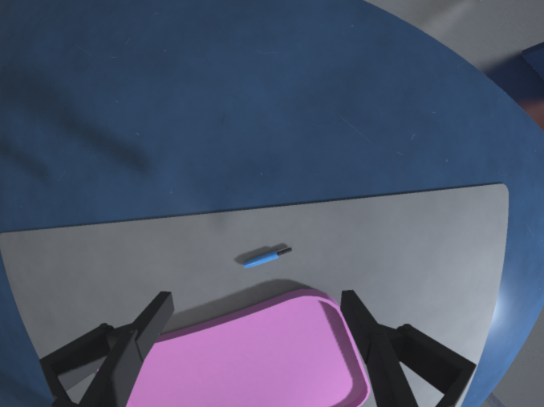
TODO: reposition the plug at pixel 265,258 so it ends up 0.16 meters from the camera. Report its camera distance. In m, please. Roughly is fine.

Approximately 0.24 meters.

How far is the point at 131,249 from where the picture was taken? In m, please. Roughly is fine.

Approximately 0.24 meters.

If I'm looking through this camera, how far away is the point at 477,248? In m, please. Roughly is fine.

I'd estimate 0.25 meters.

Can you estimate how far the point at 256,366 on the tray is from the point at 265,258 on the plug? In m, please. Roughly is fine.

Roughly 0.13 meters in a straight line.

